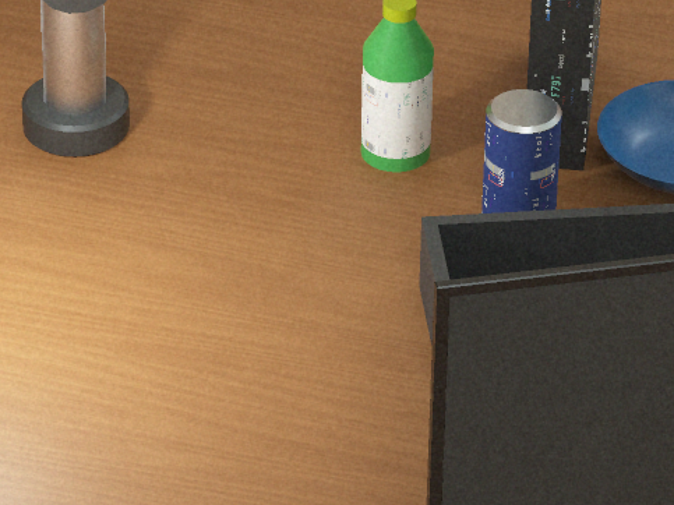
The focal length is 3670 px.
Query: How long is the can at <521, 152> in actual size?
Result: Around 0.11m
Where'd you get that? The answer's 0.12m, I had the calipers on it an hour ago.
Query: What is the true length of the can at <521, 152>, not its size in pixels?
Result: 0.12m
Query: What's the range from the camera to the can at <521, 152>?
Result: Around 3.59m
